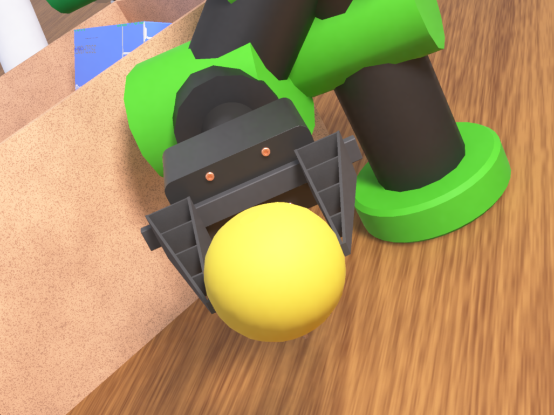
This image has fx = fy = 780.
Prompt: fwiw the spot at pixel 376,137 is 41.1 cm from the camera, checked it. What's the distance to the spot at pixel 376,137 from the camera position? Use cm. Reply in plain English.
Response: It's 41.1 cm, as stated.

